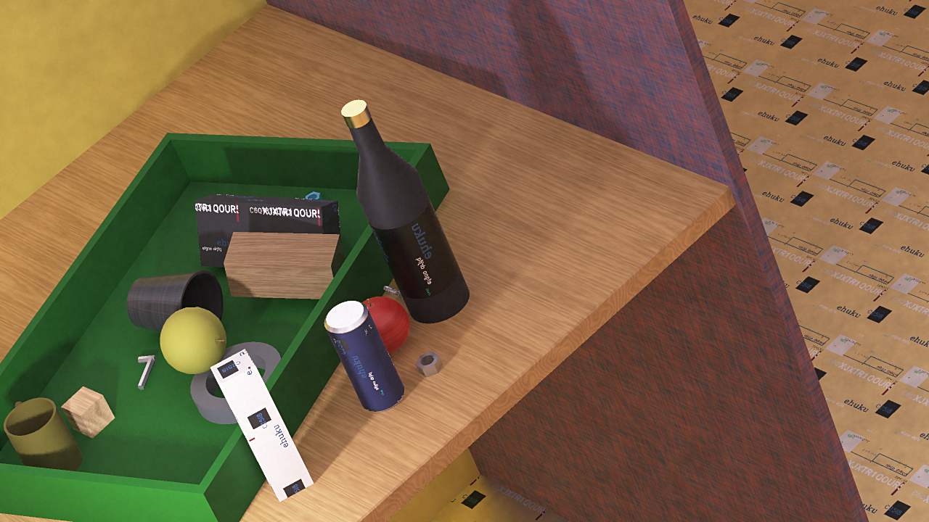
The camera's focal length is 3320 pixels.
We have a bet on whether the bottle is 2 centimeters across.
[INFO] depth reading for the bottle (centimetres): 383
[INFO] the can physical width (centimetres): 5
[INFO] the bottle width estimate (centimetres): 7
